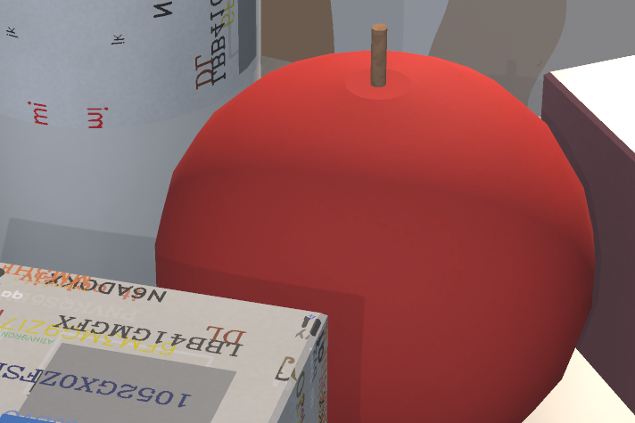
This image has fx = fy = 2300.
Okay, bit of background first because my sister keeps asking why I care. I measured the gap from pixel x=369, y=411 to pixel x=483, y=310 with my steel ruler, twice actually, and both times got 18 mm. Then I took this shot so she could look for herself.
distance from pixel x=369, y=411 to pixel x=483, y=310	18 mm.
